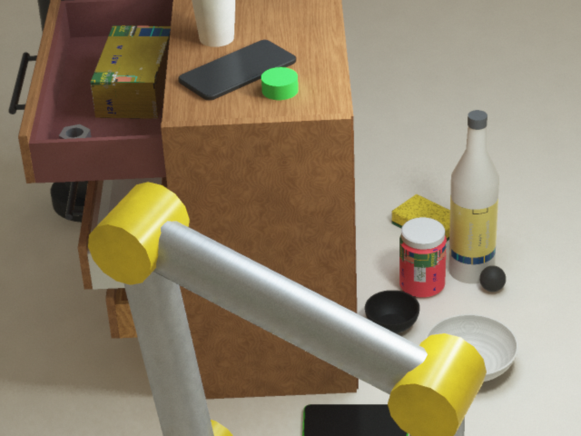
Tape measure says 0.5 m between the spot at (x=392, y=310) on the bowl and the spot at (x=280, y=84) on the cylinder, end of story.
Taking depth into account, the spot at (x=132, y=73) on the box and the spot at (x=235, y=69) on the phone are 0.16 m apart.
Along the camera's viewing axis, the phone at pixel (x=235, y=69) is 1.88 m out.
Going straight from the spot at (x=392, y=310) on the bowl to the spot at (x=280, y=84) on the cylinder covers 0.5 m.
